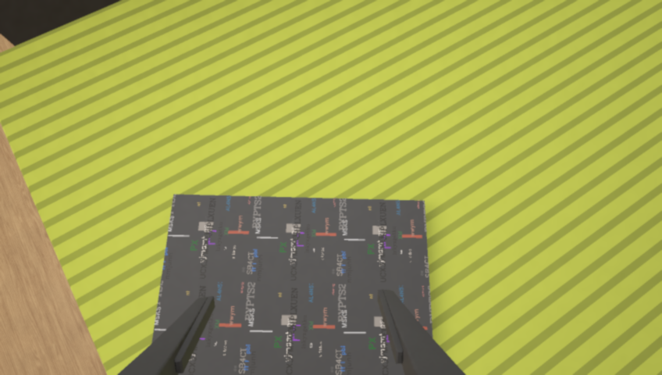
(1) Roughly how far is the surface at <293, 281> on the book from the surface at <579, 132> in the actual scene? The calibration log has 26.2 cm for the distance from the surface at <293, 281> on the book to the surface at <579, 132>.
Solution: 26.2 cm
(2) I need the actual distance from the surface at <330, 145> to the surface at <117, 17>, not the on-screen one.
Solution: 22.1 cm
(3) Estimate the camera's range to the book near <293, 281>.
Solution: 26.1 cm
